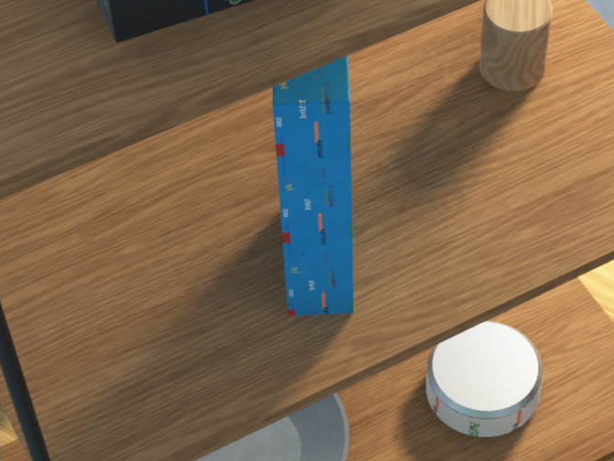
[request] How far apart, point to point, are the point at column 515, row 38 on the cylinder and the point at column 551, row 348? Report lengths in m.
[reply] About 0.322 metres
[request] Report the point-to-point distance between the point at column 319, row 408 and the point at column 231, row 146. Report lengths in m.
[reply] About 0.261 metres
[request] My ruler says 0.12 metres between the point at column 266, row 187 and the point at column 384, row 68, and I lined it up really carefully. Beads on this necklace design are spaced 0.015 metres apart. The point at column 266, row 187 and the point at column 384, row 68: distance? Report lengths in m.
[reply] 0.12 metres
